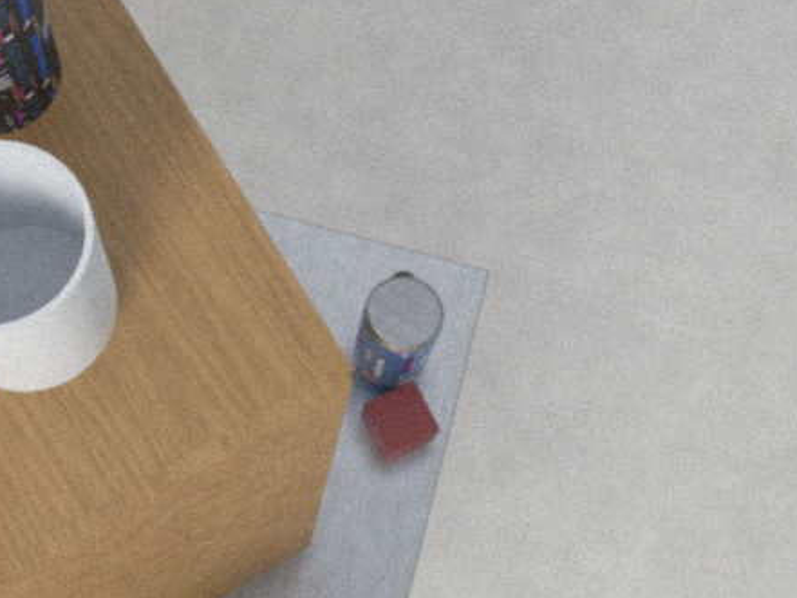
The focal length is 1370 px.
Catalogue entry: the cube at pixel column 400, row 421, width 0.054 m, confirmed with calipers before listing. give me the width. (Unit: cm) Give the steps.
Actual size = 5.4 cm (given)
Answer: 5.4 cm
